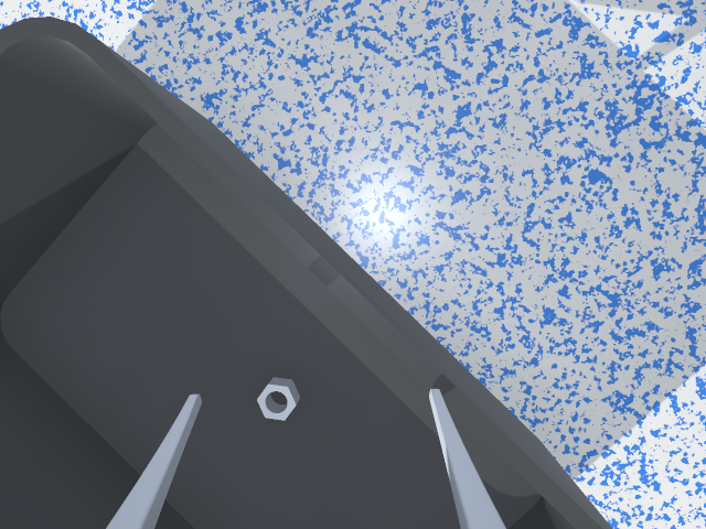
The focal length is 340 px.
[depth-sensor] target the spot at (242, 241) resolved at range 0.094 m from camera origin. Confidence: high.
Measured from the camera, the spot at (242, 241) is 0.094 m away.
